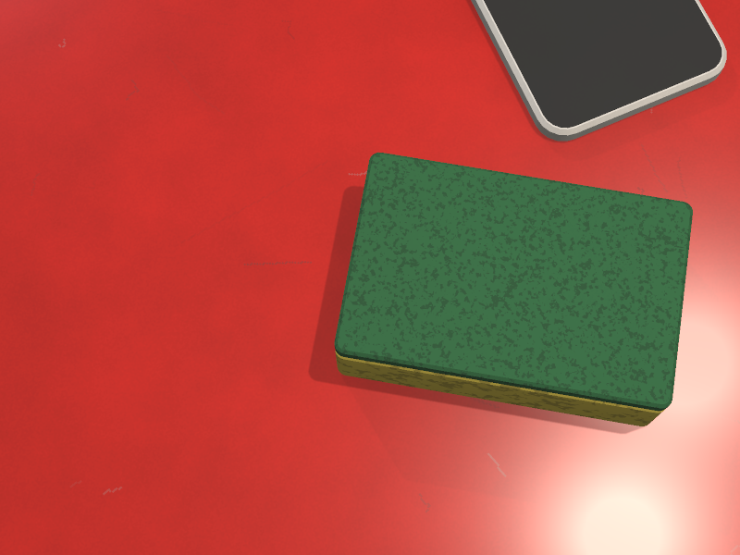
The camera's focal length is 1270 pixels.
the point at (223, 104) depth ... 43.5 centimetres.
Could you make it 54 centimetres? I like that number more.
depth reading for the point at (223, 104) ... 43.5 centimetres.
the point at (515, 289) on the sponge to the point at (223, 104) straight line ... 12.5 centimetres.
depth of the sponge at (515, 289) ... 38.2 centimetres.
